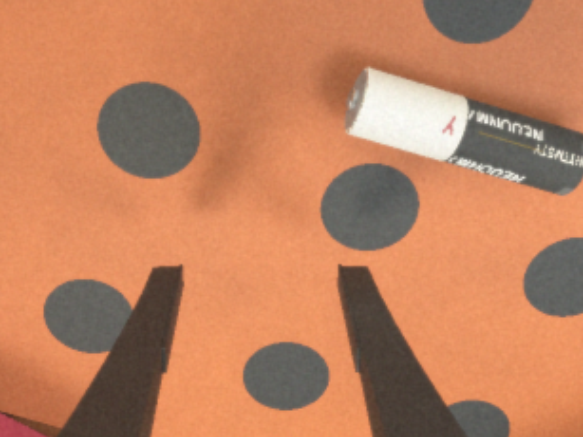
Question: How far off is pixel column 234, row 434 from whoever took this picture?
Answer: 198 millimeters

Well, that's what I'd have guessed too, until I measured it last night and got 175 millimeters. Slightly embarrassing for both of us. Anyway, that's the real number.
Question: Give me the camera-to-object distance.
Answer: 175 millimeters

